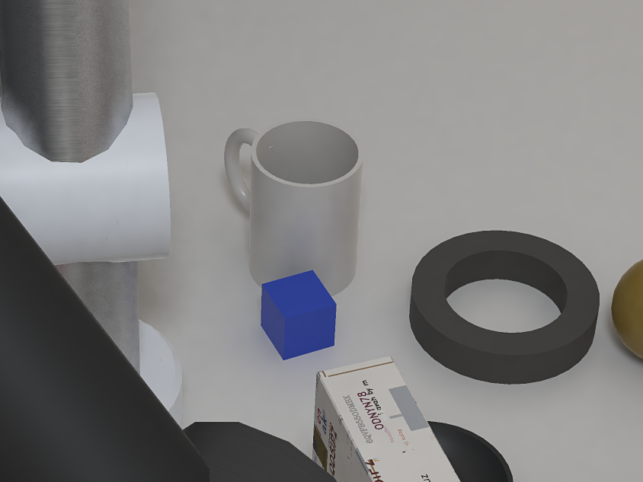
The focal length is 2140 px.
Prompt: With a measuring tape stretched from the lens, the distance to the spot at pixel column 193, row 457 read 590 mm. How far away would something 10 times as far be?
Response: 5900 mm.

